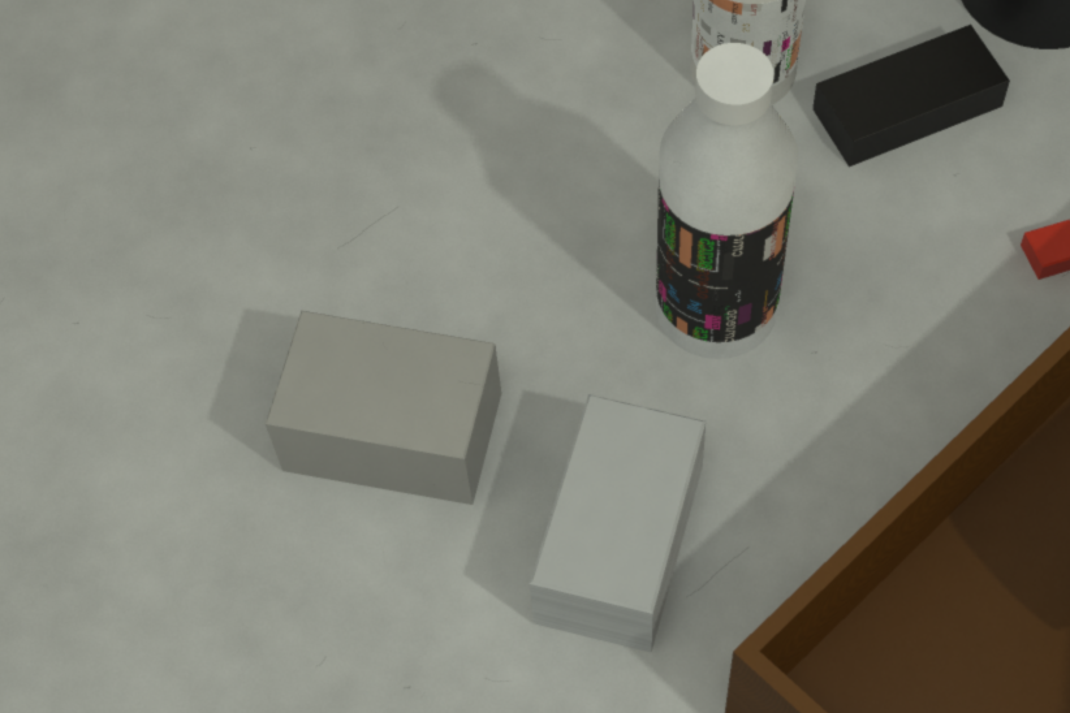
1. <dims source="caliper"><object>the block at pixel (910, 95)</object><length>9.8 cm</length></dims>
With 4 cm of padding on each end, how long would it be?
It works out to 17.8 cm.
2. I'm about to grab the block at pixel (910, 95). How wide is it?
4.7 cm wide.
